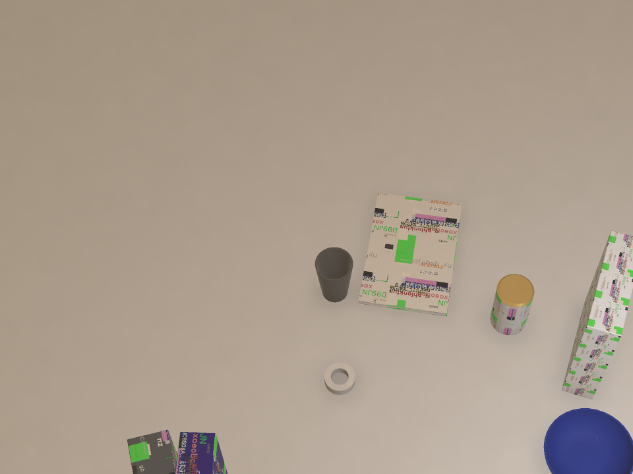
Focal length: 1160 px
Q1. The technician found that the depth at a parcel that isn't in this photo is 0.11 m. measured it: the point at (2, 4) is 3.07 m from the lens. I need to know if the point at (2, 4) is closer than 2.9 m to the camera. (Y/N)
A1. N

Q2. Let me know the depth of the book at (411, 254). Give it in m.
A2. 2.63

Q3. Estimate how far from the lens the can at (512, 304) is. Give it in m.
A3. 2.41

